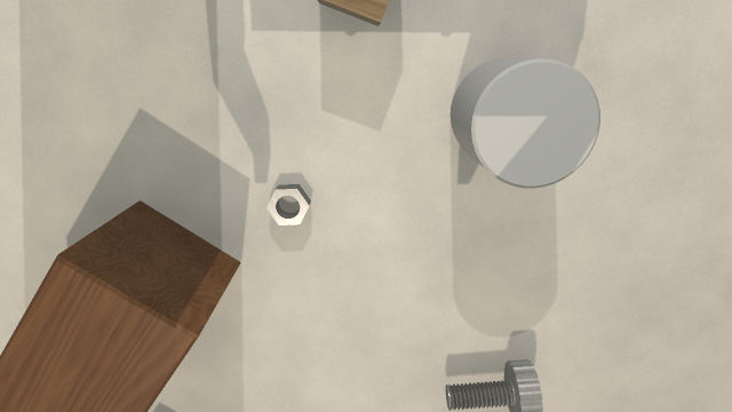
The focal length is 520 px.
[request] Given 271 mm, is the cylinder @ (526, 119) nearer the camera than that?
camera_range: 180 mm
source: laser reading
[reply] yes
